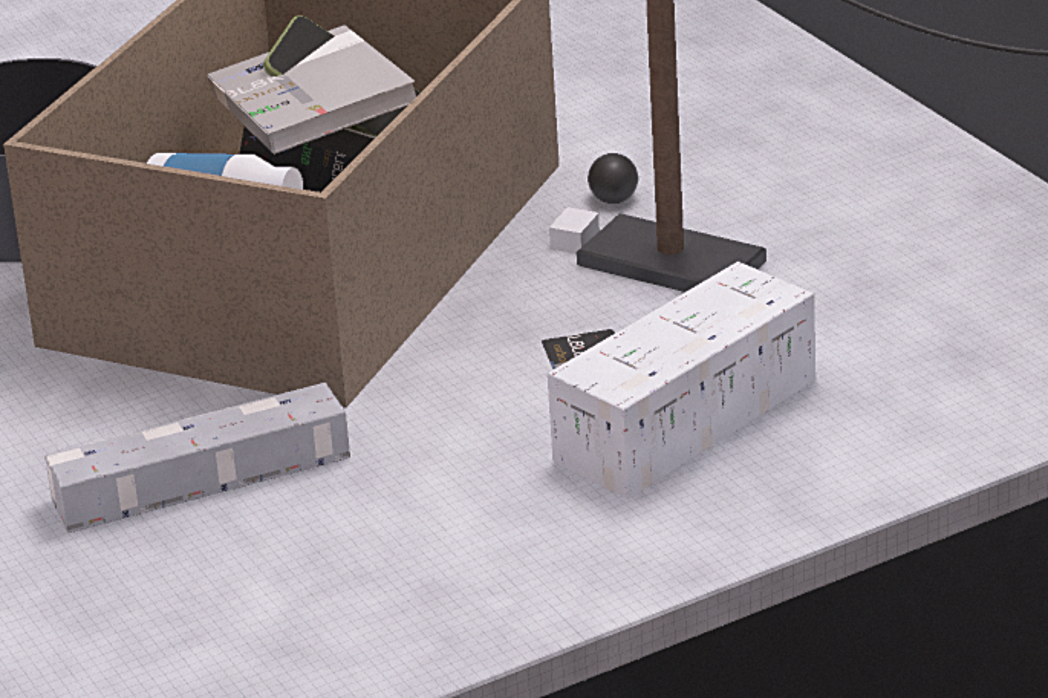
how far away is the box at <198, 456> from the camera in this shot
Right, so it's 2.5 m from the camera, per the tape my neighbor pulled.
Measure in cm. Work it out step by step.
Depth ≈ 250.0 cm (your figure)
So the depth is 250.0 cm.
